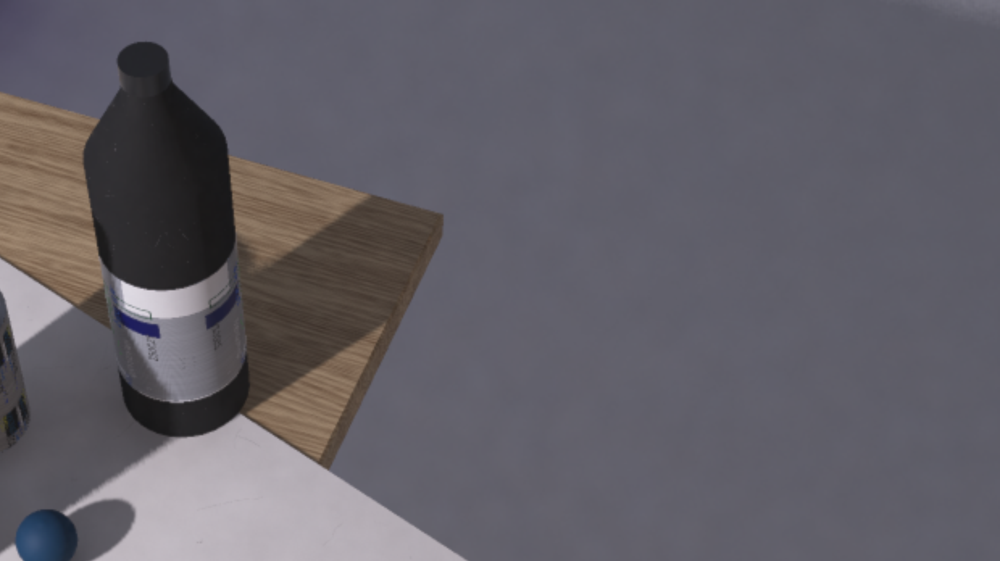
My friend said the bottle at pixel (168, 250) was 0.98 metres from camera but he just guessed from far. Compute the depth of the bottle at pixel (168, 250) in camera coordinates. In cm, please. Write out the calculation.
Actual size ≈ 8.5 cm
Edge pixels: (99, 250), (234, 227)
Size in pixels = √((234 − 99)² + (250 − 227)²) = 137 px
Focal length ≈ 2140 px
Depth = focal length × actual size / size in pixels = 2140 × 8.5 / 137 = 132.8 cm
